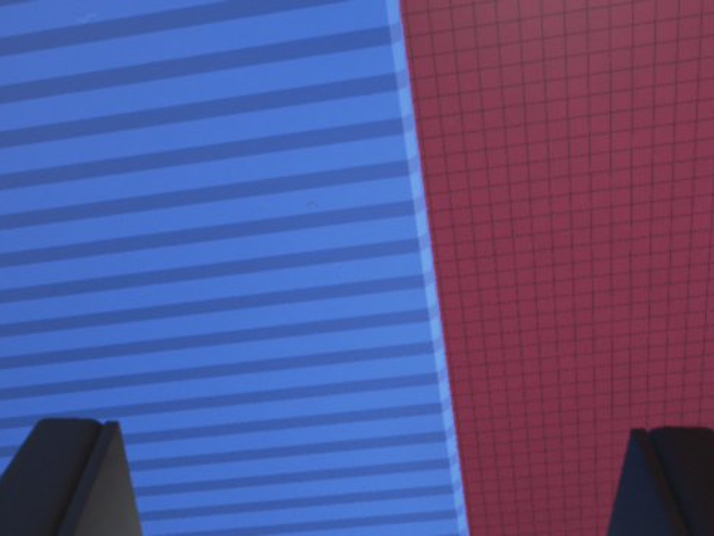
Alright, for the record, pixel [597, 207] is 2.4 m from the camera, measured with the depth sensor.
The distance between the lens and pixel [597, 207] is 2.4 m.
